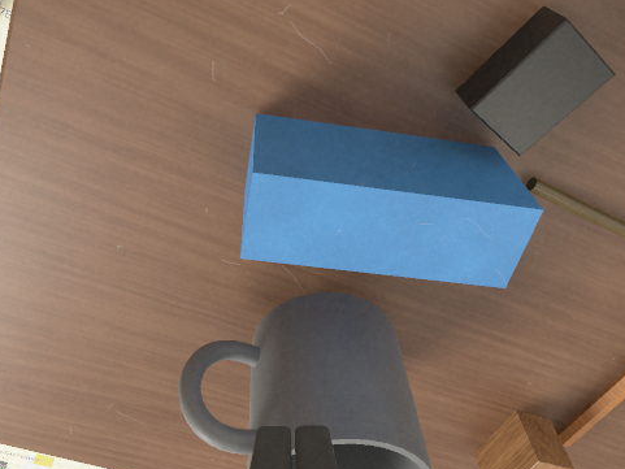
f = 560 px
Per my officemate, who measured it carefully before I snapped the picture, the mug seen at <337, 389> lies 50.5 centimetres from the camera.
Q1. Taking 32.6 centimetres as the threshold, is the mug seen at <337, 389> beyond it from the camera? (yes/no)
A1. Yes.

